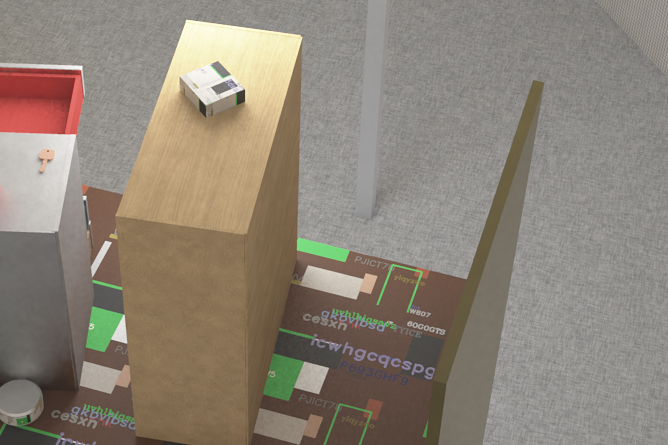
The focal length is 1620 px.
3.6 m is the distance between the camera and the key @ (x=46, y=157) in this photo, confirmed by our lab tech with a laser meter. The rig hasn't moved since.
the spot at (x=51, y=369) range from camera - 3.79 m
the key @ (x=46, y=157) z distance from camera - 3.6 m
